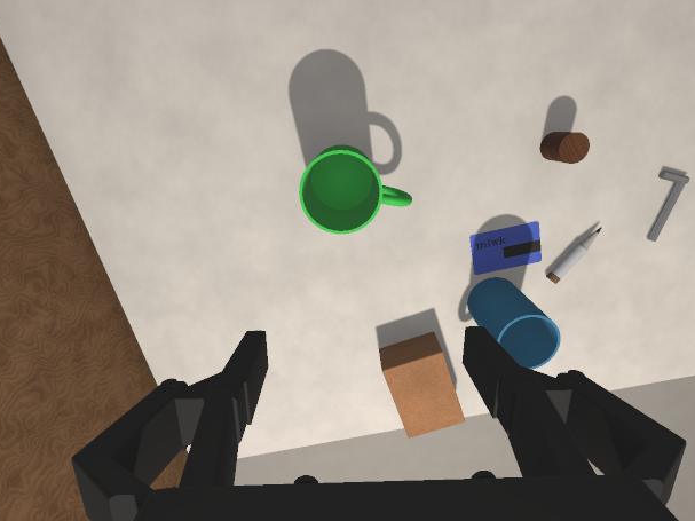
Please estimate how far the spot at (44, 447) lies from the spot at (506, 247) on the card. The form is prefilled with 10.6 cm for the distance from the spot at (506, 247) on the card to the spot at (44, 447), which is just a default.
approx 54.1 cm

